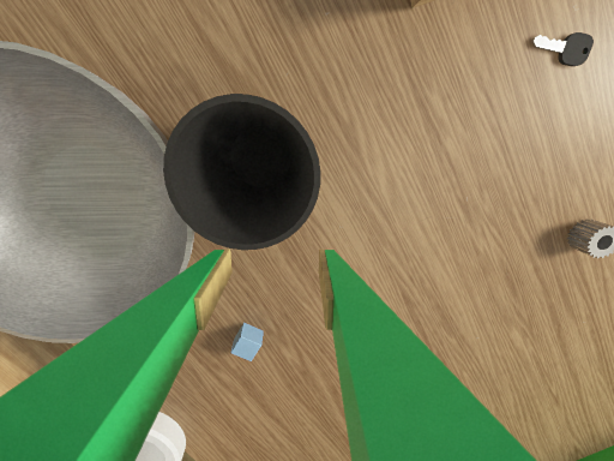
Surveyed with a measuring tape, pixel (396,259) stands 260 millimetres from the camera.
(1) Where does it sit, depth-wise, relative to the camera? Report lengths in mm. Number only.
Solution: 260
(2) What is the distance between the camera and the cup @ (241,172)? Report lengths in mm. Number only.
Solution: 225
